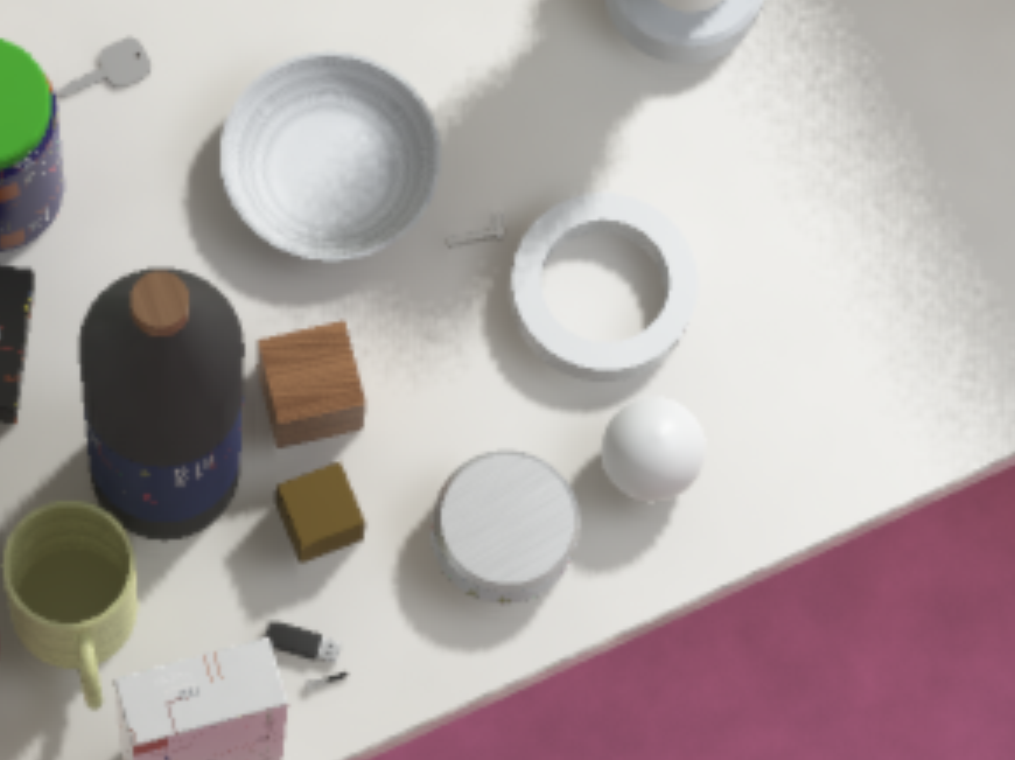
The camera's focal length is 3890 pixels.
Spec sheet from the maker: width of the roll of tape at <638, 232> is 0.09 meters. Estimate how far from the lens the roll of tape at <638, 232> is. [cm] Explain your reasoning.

True size ≈ 9.0 cm (as stated)
Opposite edges: (512, 287), (694, 287)
Size in pixels = 694 - 512 = 182 px
Distance = focal length * true size / size in pixels = 3890 * 9.0 / 182 = 192.4 cm
